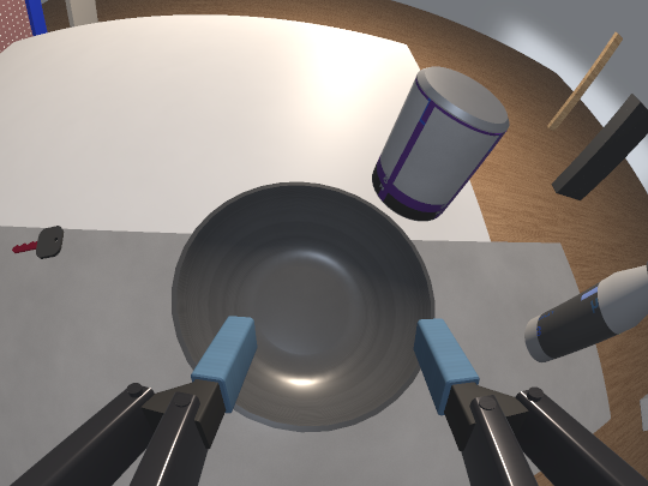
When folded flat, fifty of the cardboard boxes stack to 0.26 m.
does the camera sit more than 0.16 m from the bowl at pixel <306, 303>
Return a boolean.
True

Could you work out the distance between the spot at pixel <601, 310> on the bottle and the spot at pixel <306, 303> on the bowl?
Approx. 0.2 m.

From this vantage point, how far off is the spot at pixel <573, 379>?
Approx. 0.19 m.

